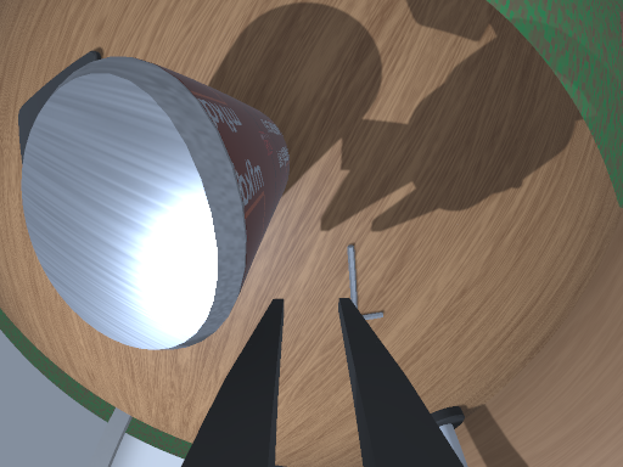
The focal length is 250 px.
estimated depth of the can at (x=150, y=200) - 0.035 m
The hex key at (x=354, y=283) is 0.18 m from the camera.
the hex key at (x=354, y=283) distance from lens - 0.18 m
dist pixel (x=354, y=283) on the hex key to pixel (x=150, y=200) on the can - 0.161 m
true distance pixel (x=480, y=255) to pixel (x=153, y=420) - 0.583 m
